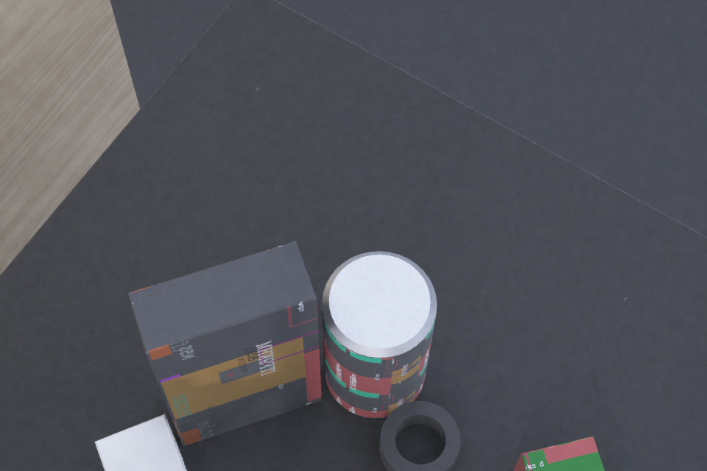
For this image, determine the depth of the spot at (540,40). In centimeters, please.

It's about 189.3cm away.

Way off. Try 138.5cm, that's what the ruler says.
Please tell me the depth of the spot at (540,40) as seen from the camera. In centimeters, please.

The camera is 138.5cm from the spot at (540,40).

